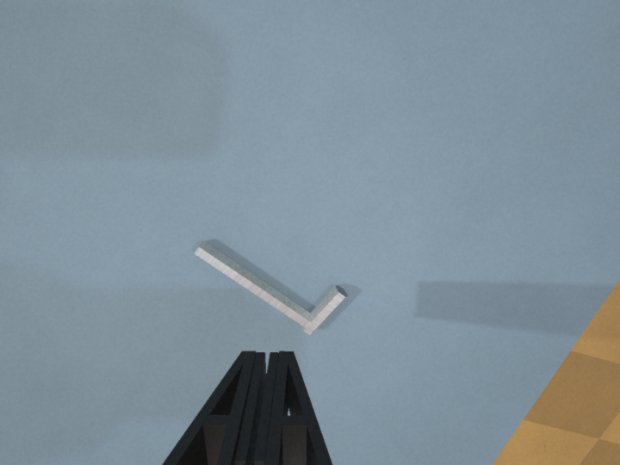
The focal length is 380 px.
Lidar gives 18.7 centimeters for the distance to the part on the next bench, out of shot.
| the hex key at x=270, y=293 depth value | 12.8 centimeters |
